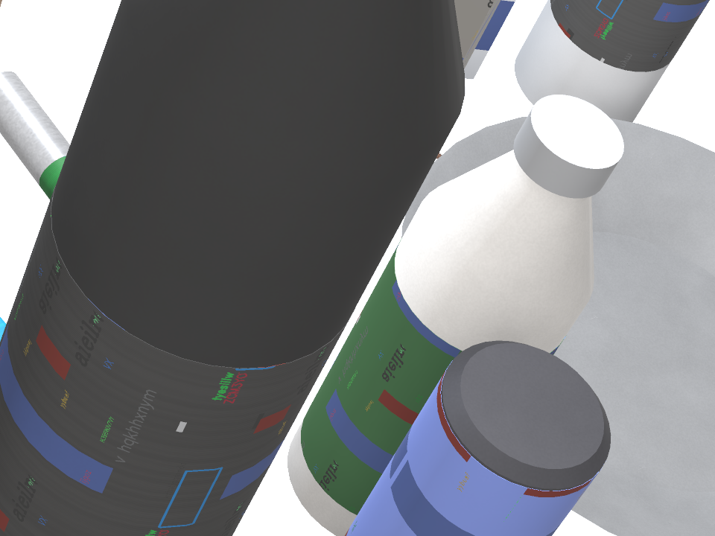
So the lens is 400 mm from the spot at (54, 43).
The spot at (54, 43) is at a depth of 400 mm.
